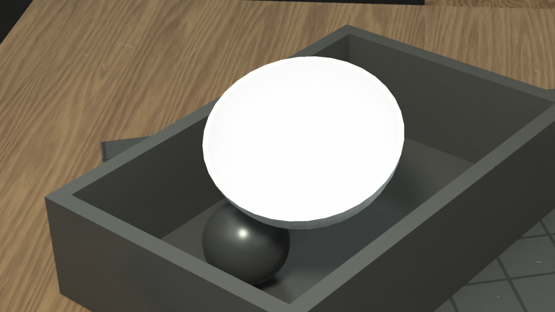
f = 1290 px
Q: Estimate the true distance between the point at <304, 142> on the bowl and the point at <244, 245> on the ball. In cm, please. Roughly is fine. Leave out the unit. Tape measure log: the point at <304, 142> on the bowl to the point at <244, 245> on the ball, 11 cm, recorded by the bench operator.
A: 11
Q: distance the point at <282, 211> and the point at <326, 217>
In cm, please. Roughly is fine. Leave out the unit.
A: 8
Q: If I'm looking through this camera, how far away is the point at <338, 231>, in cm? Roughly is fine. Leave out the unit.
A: 112
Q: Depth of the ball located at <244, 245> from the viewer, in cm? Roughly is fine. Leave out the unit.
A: 101
